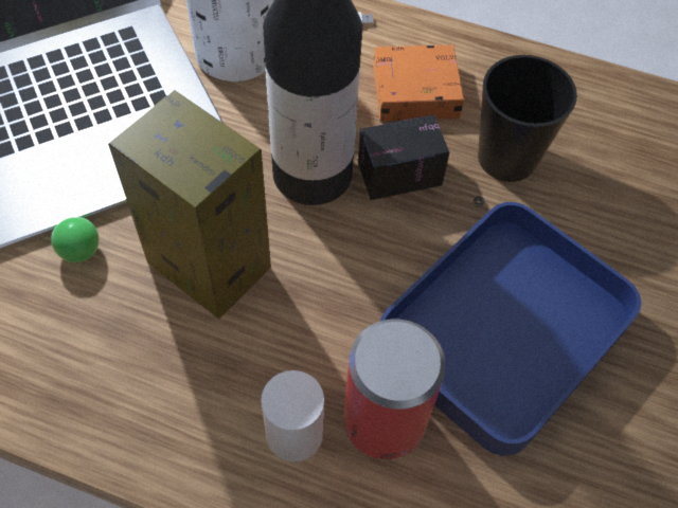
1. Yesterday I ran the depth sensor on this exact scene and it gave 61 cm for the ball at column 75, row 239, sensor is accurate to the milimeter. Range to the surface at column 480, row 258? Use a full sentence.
Measured from the camera, the surface at column 480, row 258 is 64 cm away.
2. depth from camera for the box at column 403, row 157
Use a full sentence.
The depth at the box at column 403, row 157 is 64 cm.
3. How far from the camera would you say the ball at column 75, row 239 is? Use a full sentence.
The camera sees the ball at column 75, row 239 at a depth of 61 cm.
